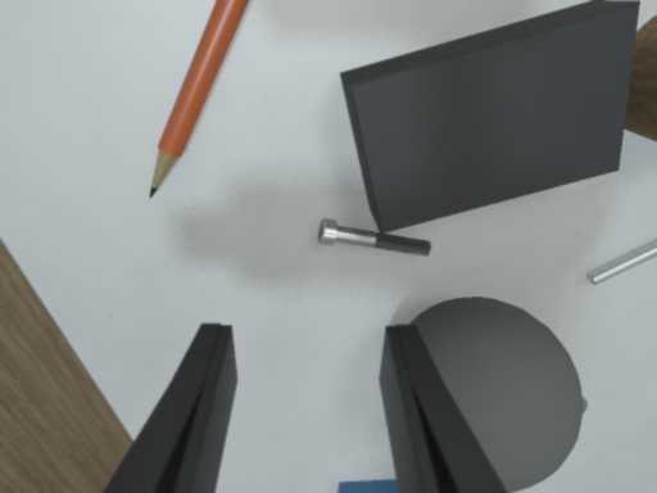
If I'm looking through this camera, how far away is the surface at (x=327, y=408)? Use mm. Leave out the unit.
199
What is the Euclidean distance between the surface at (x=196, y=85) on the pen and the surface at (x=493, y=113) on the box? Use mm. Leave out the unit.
81
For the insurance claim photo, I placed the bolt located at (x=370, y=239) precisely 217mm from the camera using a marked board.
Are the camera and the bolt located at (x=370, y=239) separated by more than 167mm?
Yes.
